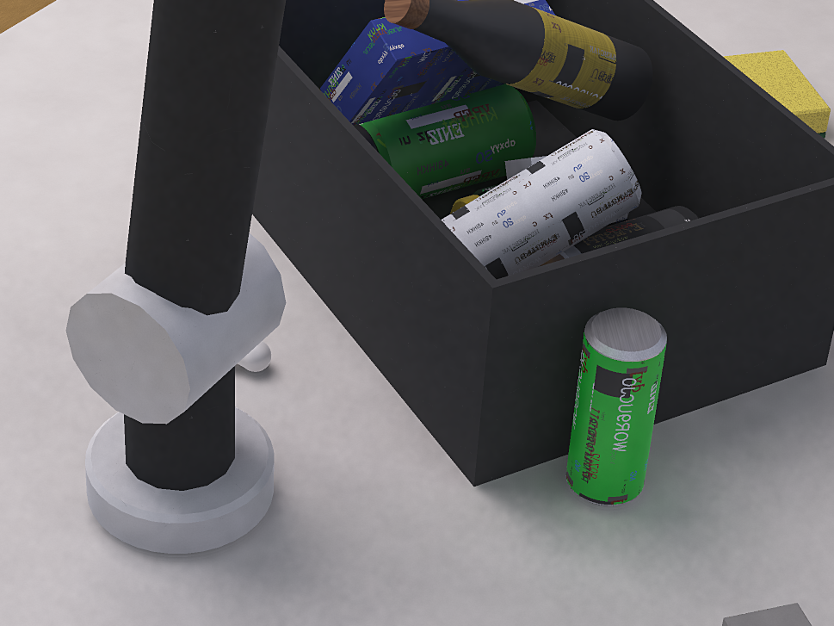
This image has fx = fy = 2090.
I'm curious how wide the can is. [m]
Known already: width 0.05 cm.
Roughly 0.05 meters. The 0.05 cm figure must have the wrong number or unit.
